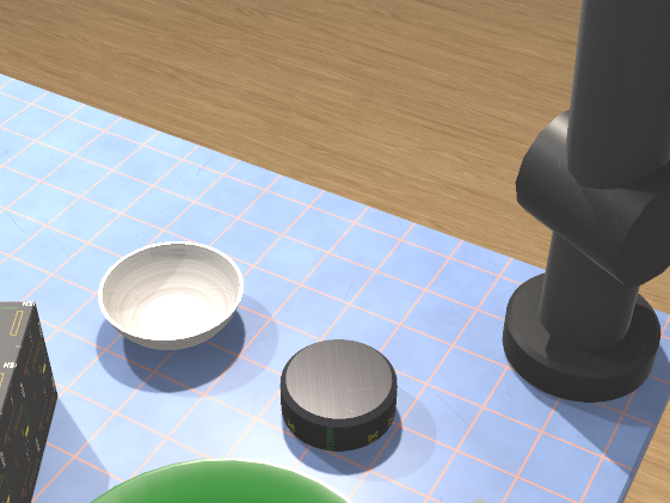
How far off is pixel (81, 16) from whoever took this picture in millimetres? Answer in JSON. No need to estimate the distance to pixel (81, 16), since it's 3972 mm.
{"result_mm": 3972}
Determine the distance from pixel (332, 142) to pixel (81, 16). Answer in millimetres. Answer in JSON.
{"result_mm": 1189}
